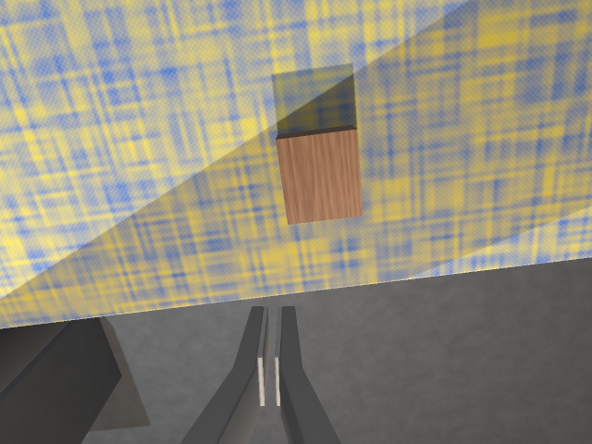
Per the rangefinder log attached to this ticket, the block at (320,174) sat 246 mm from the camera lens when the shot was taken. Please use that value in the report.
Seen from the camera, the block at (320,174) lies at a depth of 246 mm.
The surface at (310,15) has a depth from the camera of 237 mm.
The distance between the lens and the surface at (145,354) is 1833 mm.
